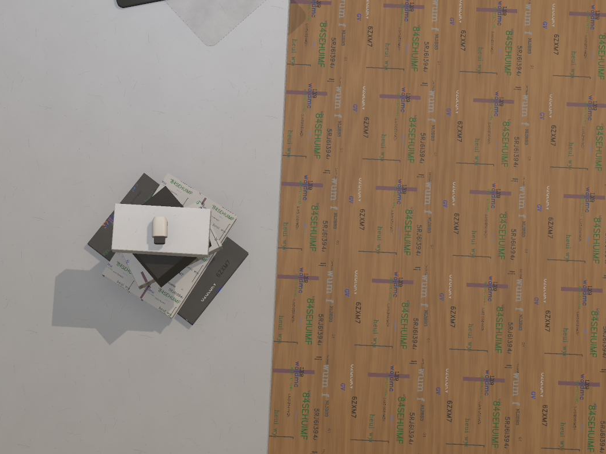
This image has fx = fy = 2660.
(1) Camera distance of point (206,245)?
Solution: 4 metres.
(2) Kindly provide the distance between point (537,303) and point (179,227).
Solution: 1.1 metres.
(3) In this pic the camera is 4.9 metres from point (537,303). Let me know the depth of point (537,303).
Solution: 4.9 metres.
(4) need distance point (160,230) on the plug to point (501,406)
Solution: 1.1 metres.
